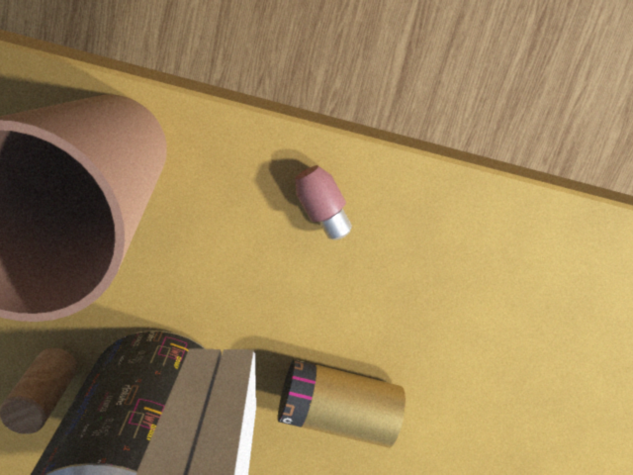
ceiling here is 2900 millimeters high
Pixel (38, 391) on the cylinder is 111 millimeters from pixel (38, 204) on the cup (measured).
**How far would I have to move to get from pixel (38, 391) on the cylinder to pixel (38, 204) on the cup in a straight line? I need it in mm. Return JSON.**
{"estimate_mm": 111}

